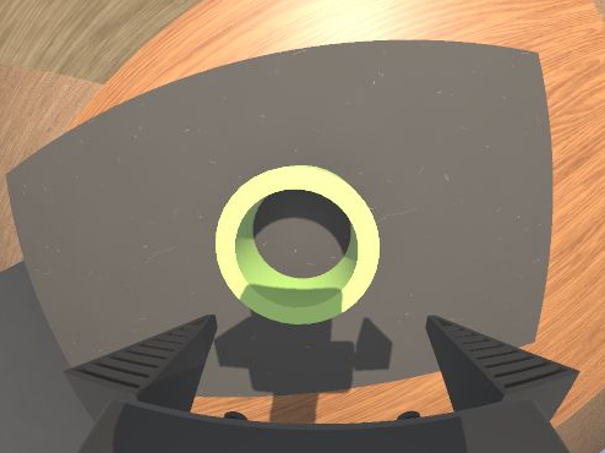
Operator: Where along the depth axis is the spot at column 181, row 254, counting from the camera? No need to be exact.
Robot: 23 centimeters
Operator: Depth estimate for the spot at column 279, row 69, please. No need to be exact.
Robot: 19 centimeters
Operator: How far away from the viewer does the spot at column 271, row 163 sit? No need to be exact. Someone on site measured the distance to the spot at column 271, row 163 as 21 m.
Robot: I think there's been a mix-up: it looks like 21 centimeters, not 21 m.
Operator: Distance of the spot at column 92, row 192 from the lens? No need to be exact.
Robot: 23 centimeters
